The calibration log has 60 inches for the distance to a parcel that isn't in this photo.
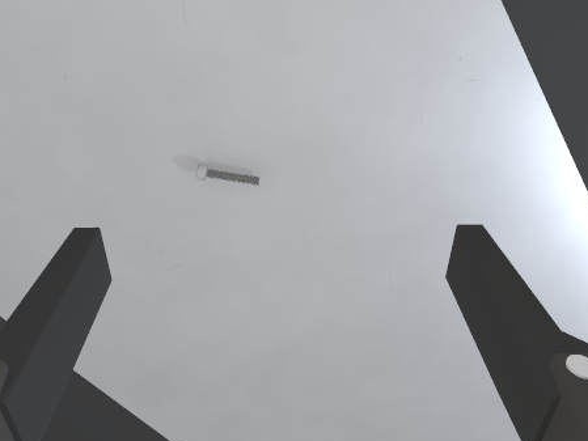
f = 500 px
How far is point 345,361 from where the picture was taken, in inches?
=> Approximately 12.2 inches.
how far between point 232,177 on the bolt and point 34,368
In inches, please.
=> About 6.1 inches apart.
